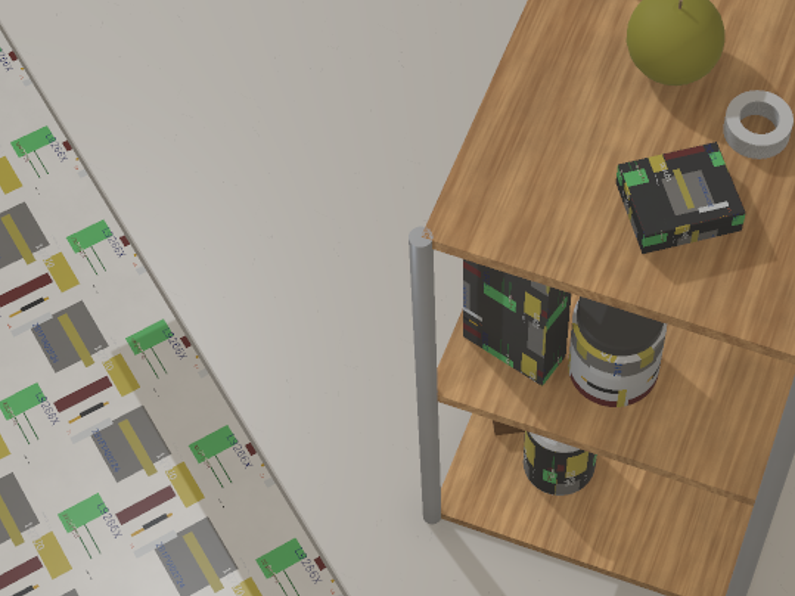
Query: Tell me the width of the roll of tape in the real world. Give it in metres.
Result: Approx. 0.05 m
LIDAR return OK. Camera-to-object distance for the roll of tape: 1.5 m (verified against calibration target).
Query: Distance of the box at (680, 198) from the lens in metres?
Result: Approx. 1.44 m
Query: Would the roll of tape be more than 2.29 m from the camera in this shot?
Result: No
